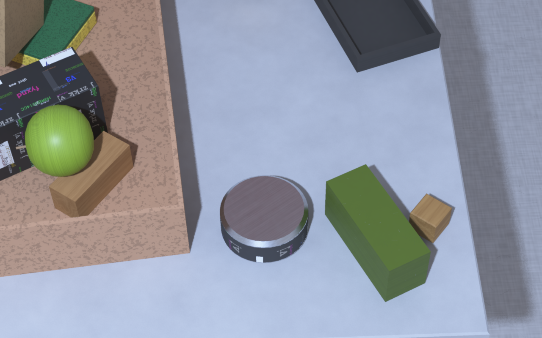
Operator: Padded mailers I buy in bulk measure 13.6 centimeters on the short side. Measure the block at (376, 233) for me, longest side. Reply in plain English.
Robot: around 12.7 centimeters
